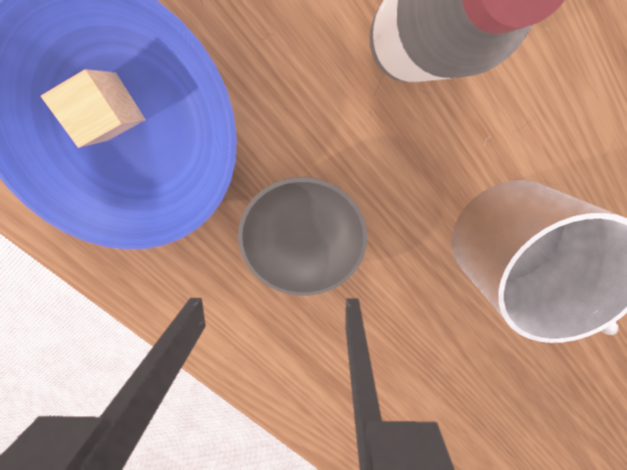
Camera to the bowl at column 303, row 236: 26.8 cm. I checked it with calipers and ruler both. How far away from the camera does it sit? The depth is 26.8 cm.
